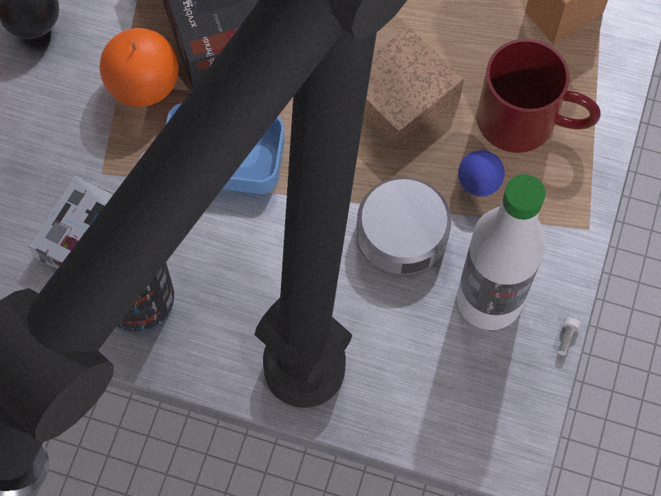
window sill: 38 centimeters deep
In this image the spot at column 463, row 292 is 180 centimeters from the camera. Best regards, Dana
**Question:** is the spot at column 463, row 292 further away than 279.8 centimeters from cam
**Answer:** Nope

